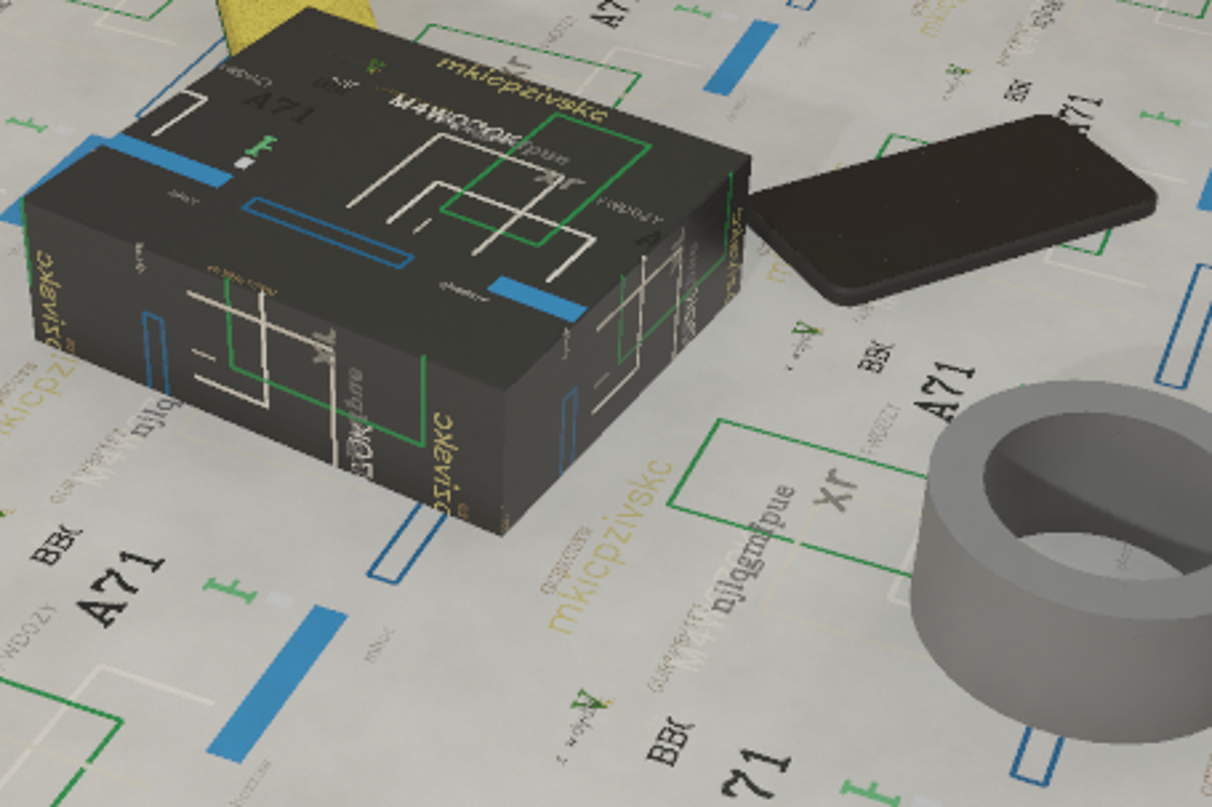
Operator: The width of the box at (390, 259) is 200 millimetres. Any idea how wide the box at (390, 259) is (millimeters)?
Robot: 200 millimetres
